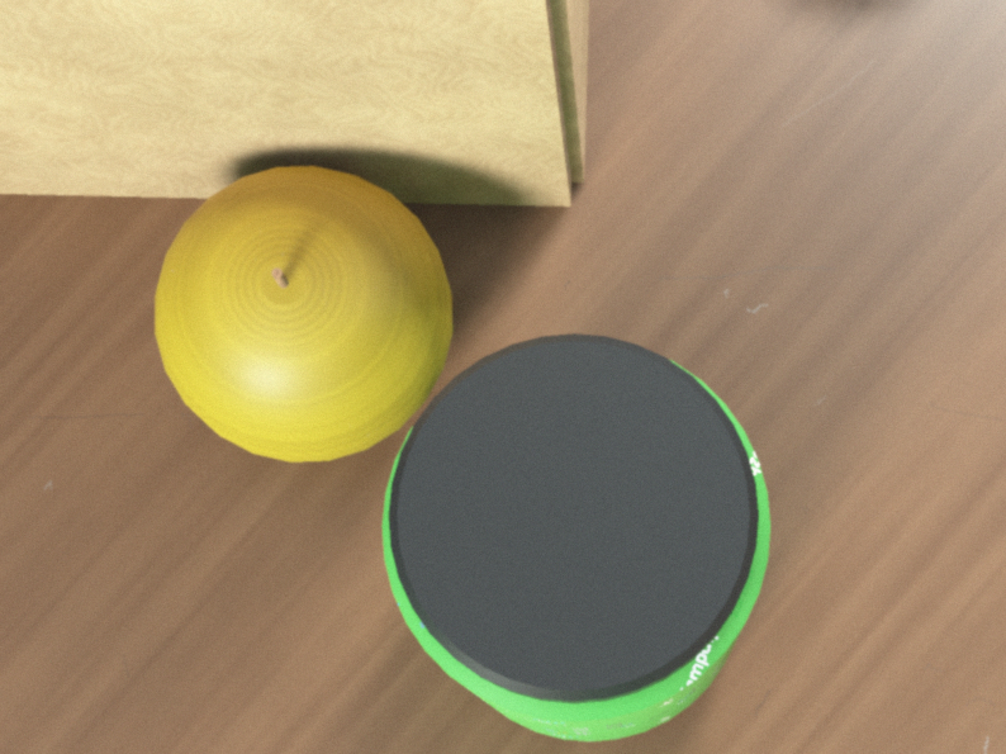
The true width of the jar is 0.08 m.
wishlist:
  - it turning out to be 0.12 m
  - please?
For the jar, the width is 0.08 m.
